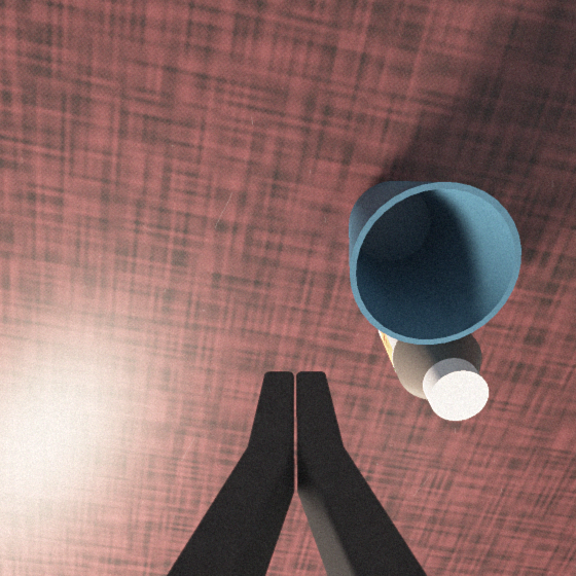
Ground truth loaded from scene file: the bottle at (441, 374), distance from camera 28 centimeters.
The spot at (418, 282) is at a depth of 34.2 centimeters.
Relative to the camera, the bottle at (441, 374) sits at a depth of 28 centimeters.
